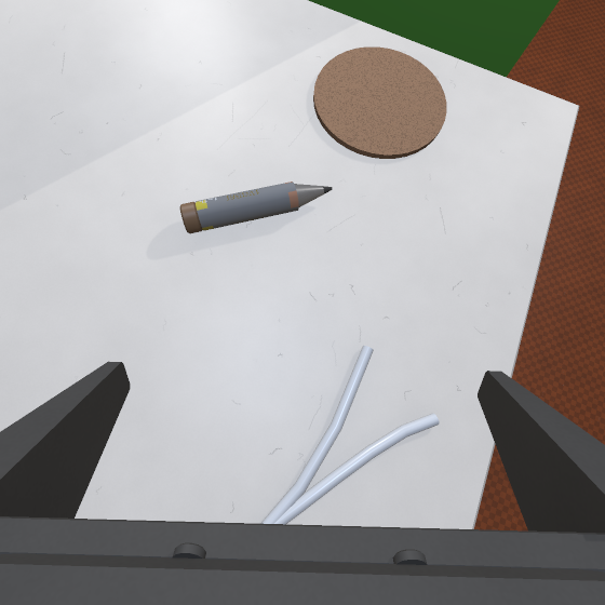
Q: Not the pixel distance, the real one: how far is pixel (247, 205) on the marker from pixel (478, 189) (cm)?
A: I get 15 centimeters.
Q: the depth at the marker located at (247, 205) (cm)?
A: 20 centimeters from the camera.
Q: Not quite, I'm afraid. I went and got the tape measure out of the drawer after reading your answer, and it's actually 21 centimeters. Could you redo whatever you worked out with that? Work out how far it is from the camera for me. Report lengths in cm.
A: It's 21 centimeters.
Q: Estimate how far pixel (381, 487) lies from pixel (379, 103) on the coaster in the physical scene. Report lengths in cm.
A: It comes to 24.9 centimeters.
